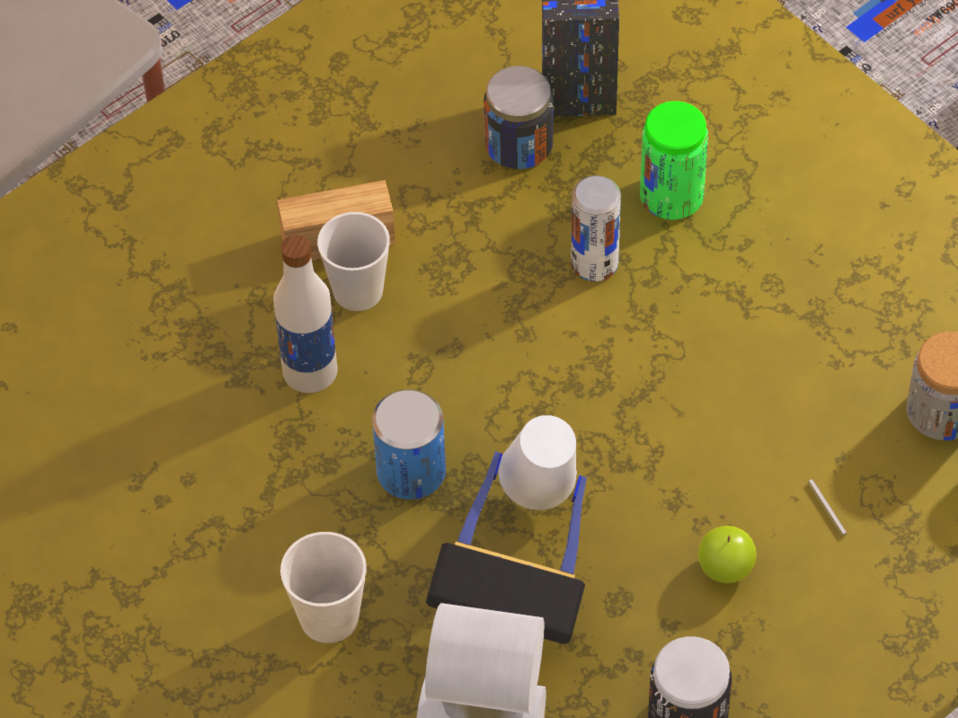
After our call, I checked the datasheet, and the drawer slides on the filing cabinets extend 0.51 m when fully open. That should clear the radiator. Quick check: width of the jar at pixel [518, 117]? About 0.08 m.
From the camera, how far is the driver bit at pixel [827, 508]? About 3.25 m.
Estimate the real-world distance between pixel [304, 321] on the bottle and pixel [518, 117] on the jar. About 0.38 m.
